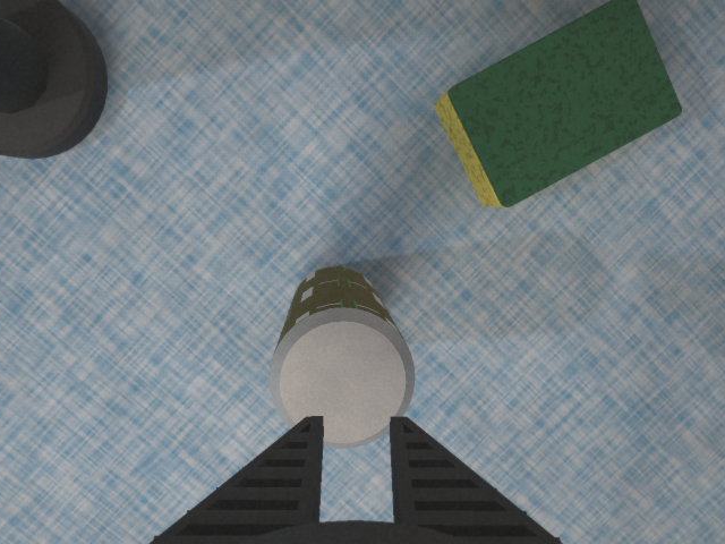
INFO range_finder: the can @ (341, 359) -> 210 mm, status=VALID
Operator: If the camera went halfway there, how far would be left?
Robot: 105 mm
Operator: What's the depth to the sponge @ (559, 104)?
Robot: 309 mm
